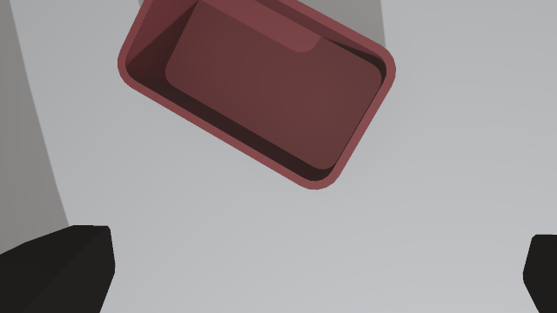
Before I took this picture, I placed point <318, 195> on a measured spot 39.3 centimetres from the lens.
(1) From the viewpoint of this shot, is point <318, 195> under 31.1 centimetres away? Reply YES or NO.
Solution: NO
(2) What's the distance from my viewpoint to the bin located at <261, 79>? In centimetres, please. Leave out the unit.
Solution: 38.9
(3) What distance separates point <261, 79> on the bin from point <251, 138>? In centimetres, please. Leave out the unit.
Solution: 5.9
